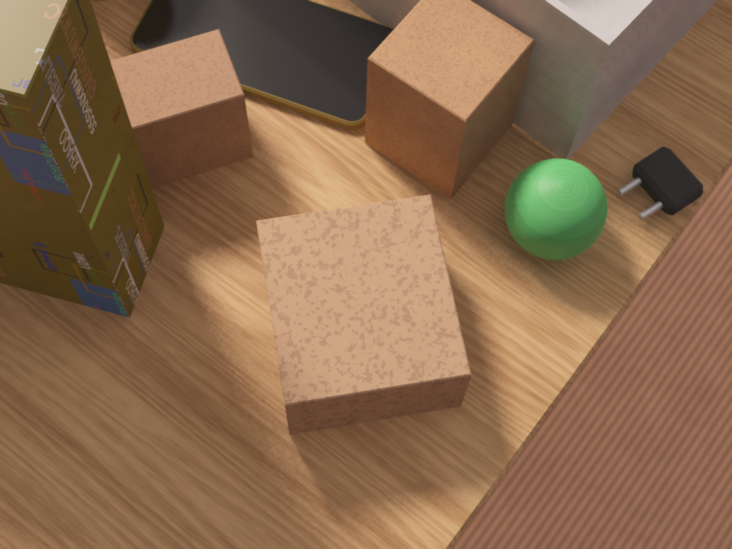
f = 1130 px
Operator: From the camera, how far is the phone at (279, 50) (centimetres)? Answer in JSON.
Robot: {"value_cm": 69.7}
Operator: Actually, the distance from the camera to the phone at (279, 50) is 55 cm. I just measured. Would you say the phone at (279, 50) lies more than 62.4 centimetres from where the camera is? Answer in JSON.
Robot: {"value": false}
